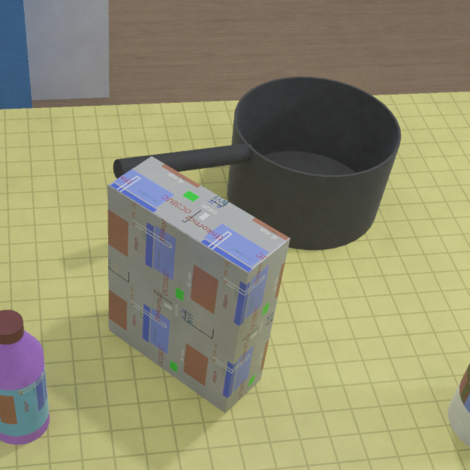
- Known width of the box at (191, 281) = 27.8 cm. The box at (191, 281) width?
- 27.8 cm, going by the figure you gave.
